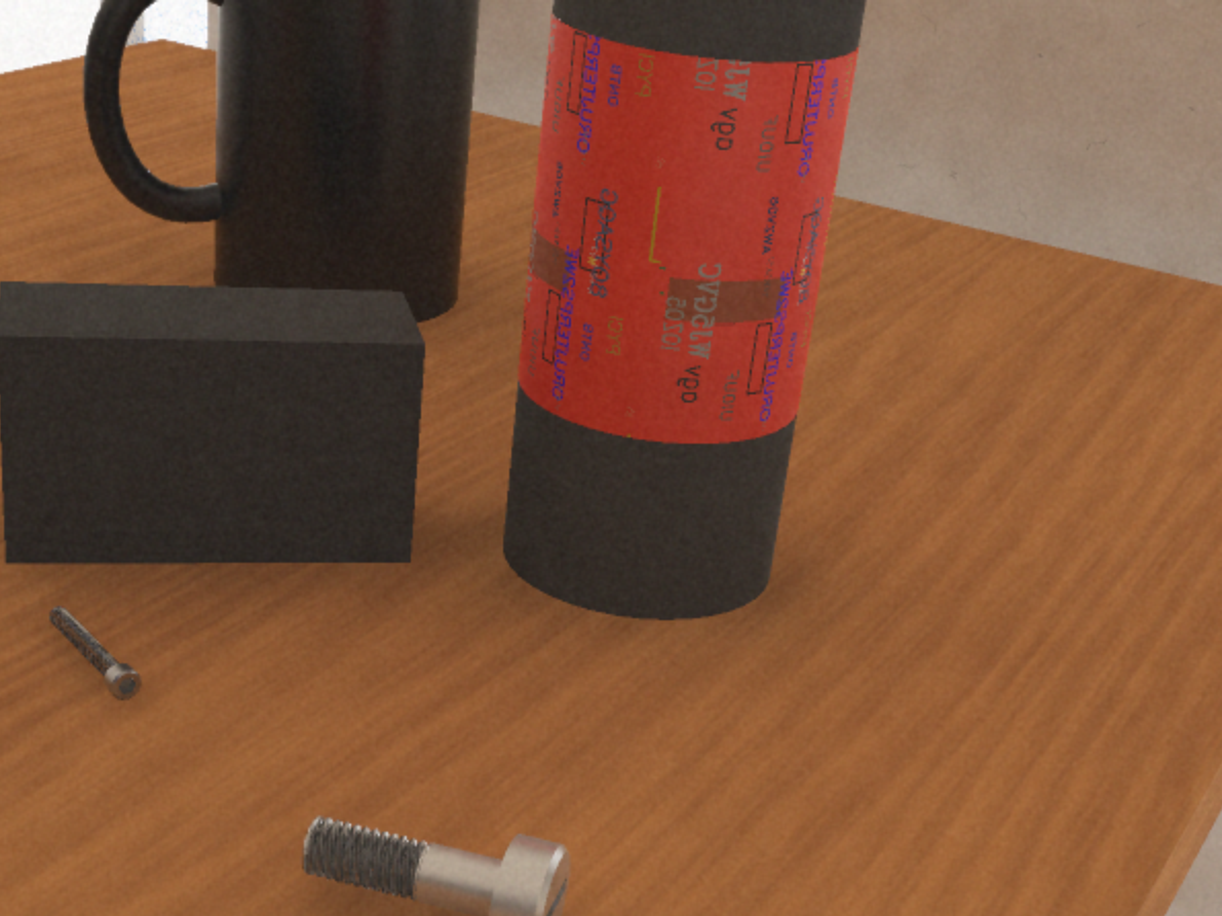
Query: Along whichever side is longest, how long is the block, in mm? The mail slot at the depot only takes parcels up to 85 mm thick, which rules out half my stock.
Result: Roughly 85 mm
